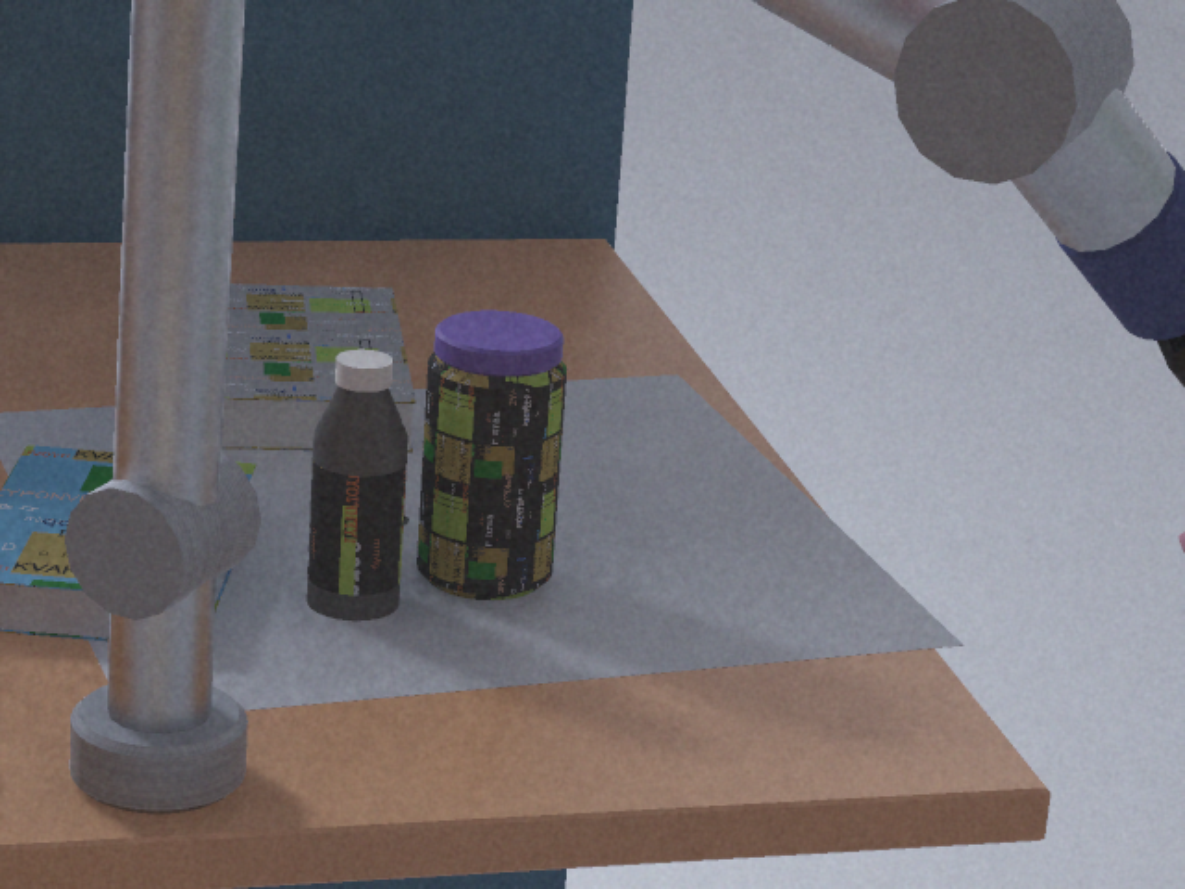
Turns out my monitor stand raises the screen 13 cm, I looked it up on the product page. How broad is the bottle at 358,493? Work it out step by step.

Depth ≈ 170.1 cm
Edges: (311, 483), (403, 487)
Size in the image = √((403 - 311)² + (487 - 483)²) = 92 px
Focal length ≈ 3200 px
Actual size = depth · size in the image / focal length = 170.1 · 92 / 3200 = 4.9 cm
